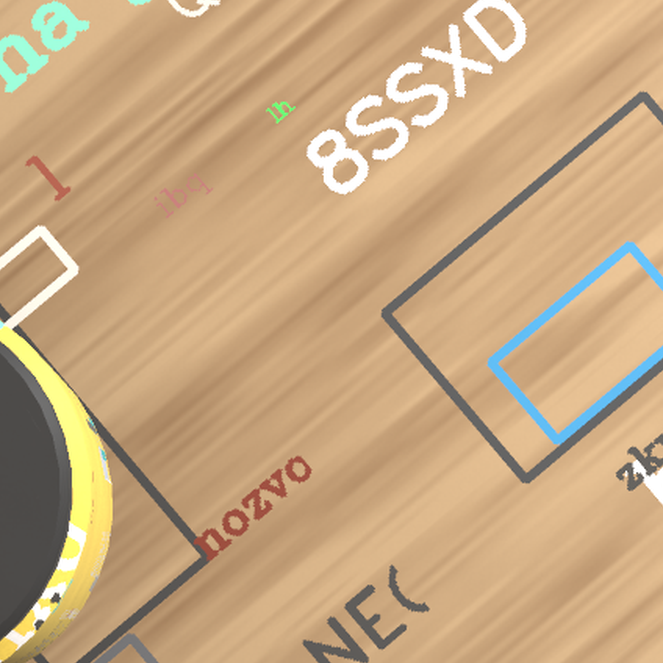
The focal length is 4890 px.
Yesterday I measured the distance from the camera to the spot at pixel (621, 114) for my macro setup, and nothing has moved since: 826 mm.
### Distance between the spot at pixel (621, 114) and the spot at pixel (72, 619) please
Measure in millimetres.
126

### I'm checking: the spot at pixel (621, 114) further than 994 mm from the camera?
No

